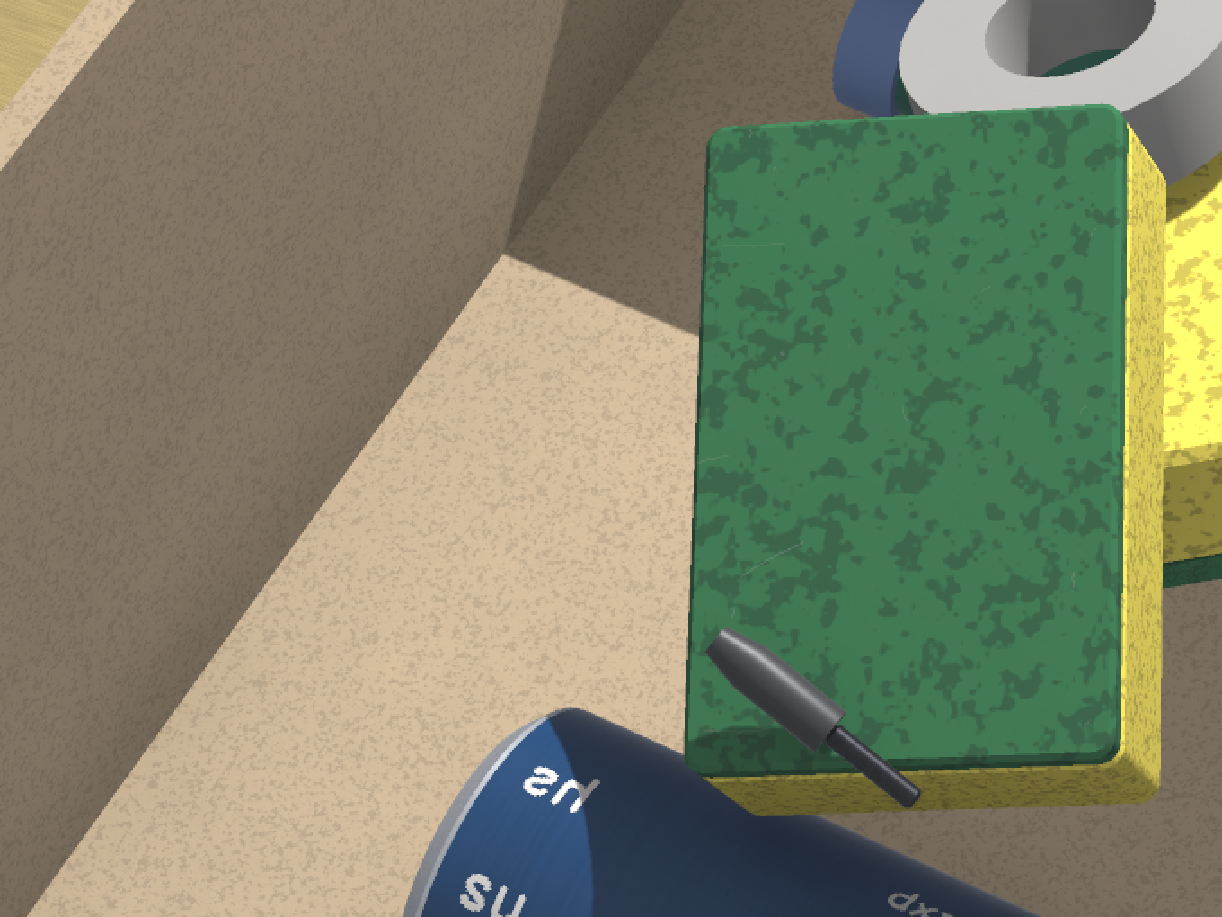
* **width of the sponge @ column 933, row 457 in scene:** 3 inches.
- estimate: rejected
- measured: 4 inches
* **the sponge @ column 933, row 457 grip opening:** 4 inches.
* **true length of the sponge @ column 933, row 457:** 6 inches.
